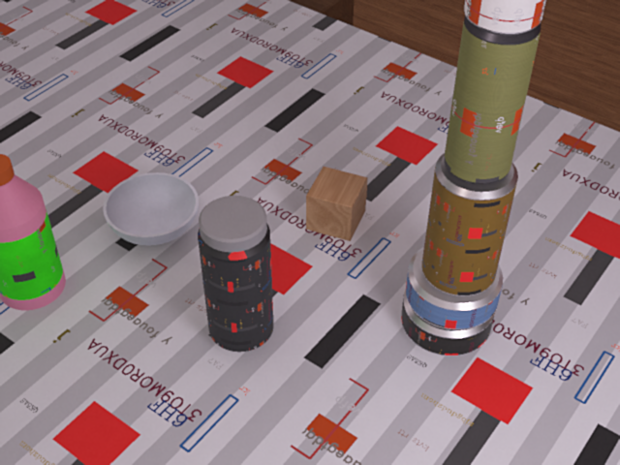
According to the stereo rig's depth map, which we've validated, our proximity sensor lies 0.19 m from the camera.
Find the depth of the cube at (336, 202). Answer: about 0.879 m
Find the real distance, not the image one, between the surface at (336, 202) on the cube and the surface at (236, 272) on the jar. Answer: about 0.188 m
